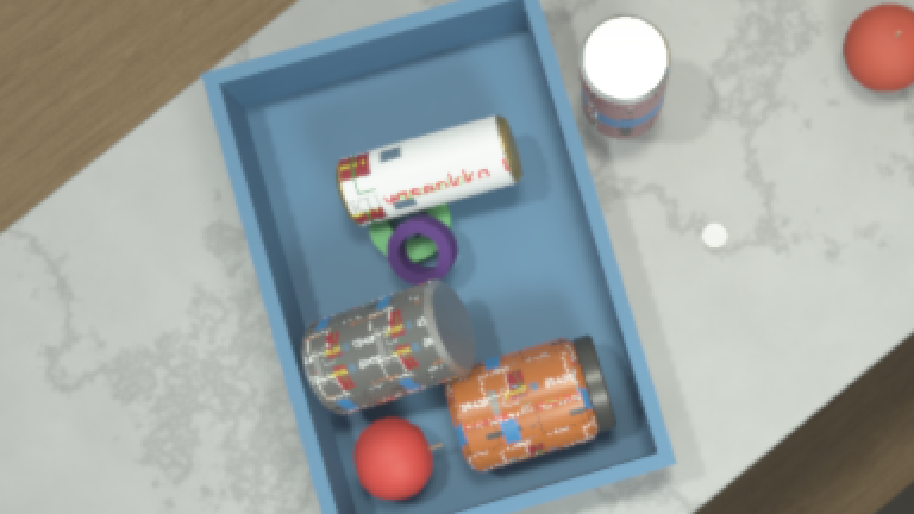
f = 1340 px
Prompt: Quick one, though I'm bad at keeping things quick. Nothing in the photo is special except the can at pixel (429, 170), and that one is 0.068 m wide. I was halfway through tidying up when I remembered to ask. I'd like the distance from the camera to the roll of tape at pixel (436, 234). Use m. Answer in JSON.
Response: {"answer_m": 1.403}

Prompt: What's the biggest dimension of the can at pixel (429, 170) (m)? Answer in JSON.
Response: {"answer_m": 0.187}

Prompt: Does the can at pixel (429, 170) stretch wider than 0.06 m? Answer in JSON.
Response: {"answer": true}

